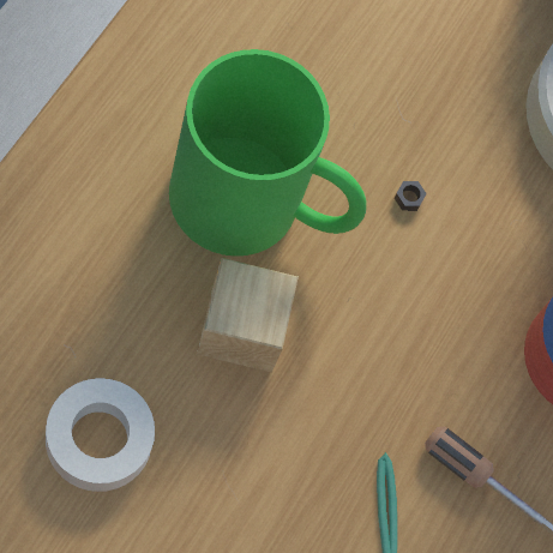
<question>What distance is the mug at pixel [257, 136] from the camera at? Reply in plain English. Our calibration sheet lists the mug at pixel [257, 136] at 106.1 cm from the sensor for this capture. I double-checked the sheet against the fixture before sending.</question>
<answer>The camera is 106.1 cm from the mug at pixel [257, 136].</answer>
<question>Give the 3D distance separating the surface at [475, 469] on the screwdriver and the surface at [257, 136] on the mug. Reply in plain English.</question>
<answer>It comes to 23.6 cm.</answer>
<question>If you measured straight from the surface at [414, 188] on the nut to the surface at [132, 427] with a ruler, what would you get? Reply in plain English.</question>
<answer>23.1 cm</answer>
